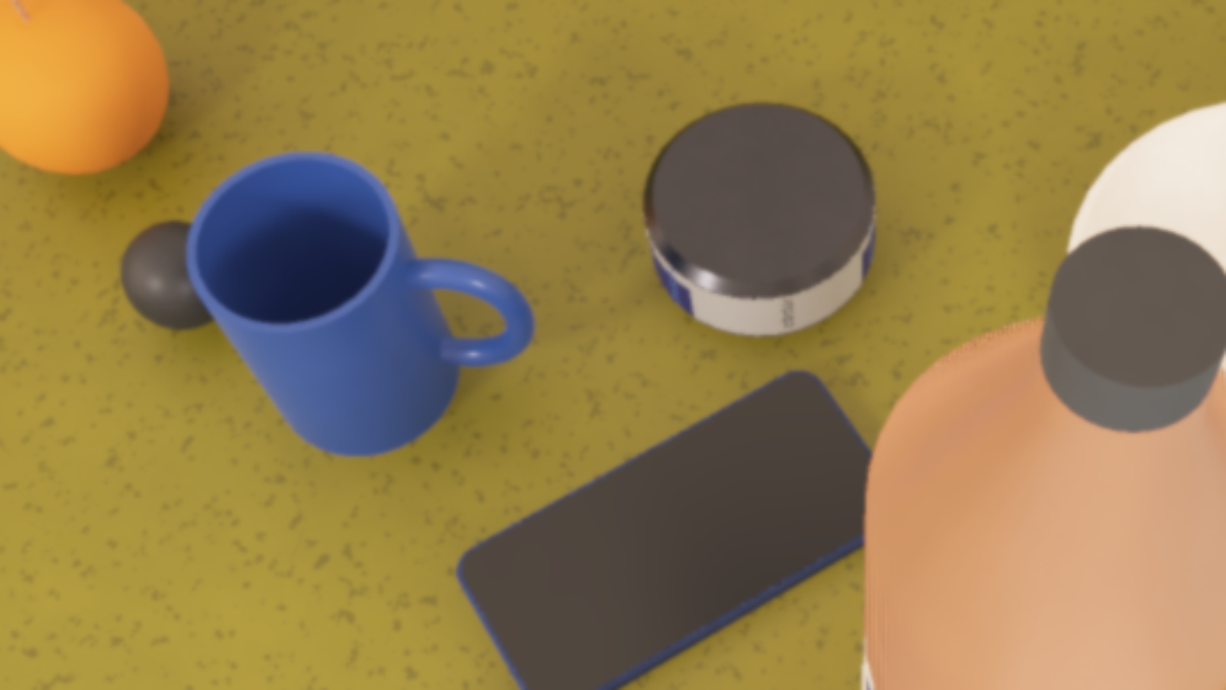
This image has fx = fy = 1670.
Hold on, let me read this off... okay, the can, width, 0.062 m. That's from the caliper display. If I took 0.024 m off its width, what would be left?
0.038 m

